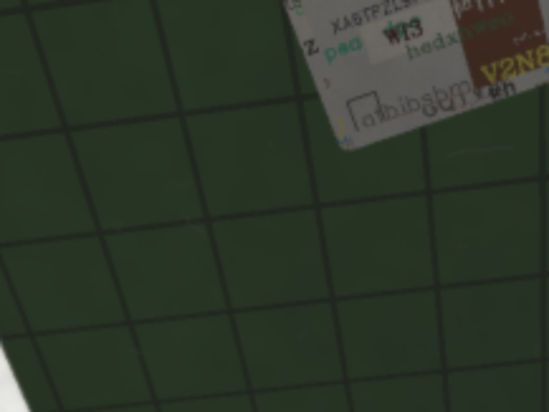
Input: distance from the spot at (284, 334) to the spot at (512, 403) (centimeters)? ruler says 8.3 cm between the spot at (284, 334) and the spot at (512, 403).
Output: 8.3 cm.
